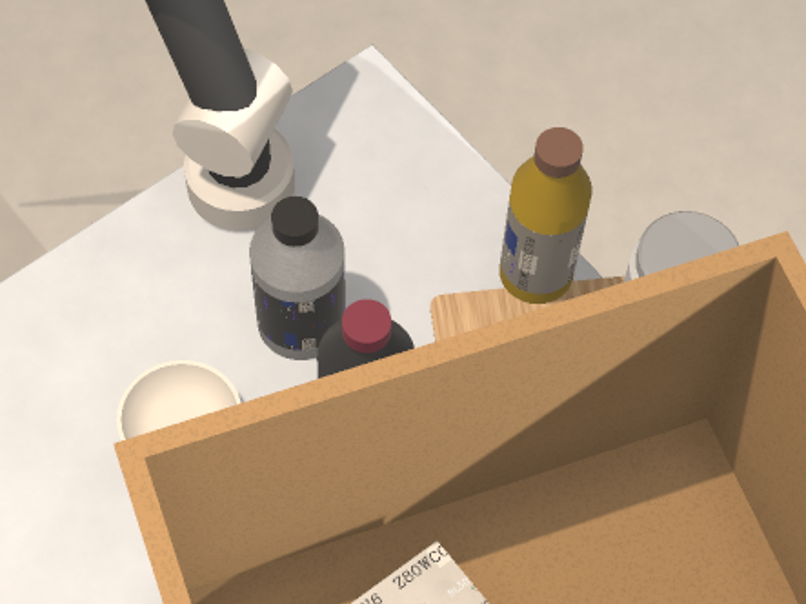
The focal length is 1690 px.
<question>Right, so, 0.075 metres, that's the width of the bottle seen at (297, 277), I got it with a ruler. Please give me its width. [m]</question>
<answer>0.075</answer>
